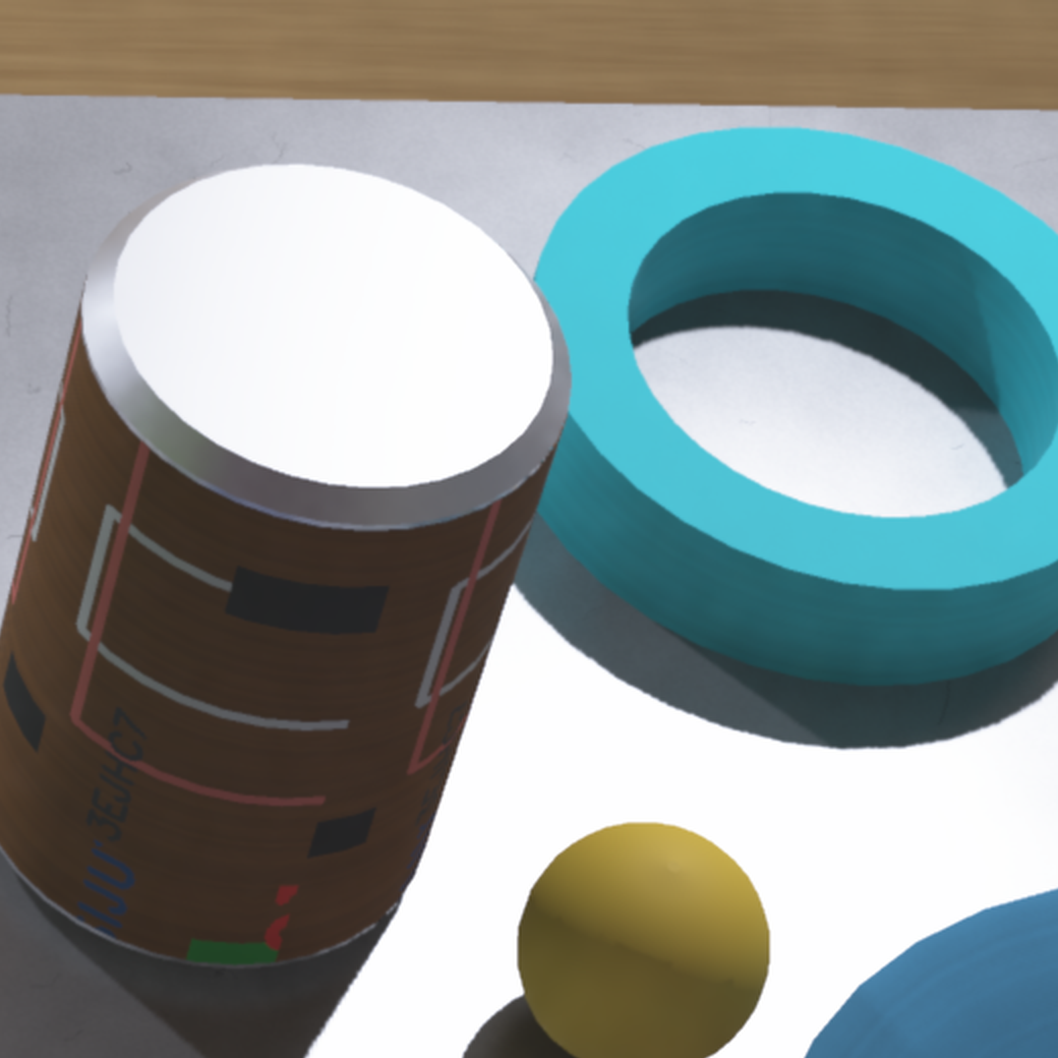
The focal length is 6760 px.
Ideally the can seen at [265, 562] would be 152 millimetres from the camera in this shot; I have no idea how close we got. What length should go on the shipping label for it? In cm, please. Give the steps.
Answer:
Distance from the camera ≈ 103.2 cm
Edges: (132, 947), (381, 179)
Size in pixels = √((381 − 132)² + (947 − 179)²) = 807 px
Physical size = distance from the camera × size in pixels / focal length = 103.2 × 807 / 6760 = 12.3 cm
